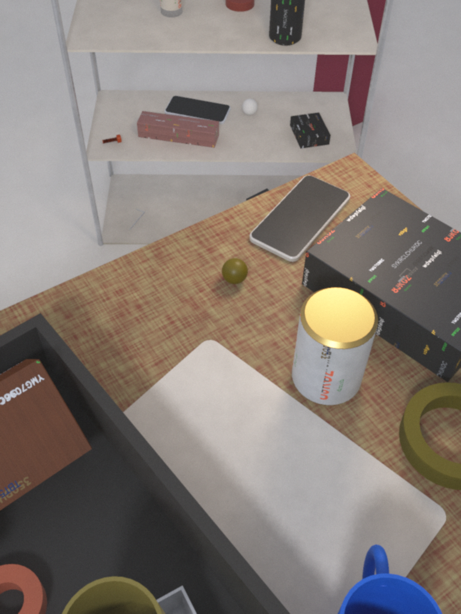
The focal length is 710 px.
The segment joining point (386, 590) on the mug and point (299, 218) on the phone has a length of 48.8 cm.
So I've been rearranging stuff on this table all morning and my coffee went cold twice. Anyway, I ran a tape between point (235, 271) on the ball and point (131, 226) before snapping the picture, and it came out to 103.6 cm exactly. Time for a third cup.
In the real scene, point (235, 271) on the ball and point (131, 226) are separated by 103.6 cm, point to point.
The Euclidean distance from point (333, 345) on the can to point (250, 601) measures 21.5 cm.
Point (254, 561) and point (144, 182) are 139.1 cm apart.
